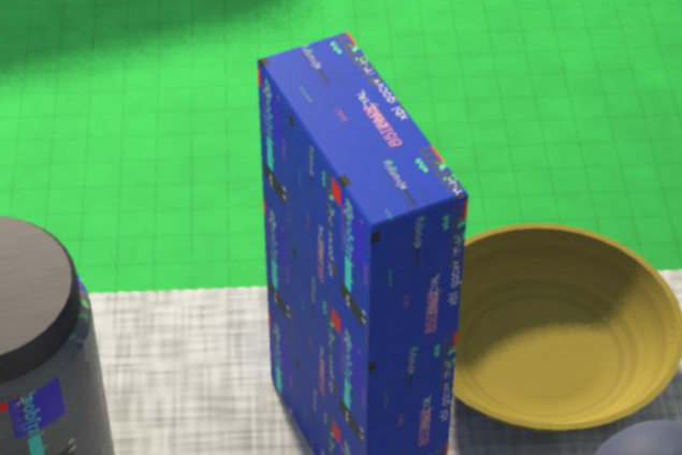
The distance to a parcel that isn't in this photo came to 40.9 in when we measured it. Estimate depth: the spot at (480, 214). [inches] 68.2
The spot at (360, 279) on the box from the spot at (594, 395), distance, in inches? 7.6
